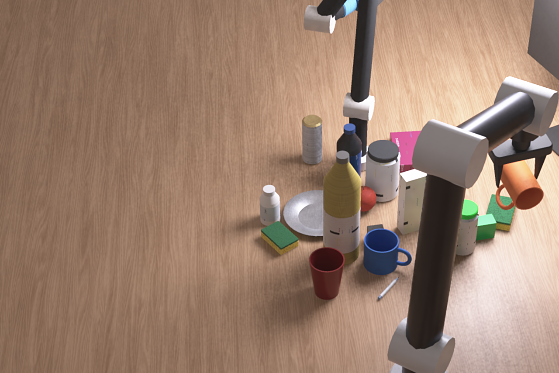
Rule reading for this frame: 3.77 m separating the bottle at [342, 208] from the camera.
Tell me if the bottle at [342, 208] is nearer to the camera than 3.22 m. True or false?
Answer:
false
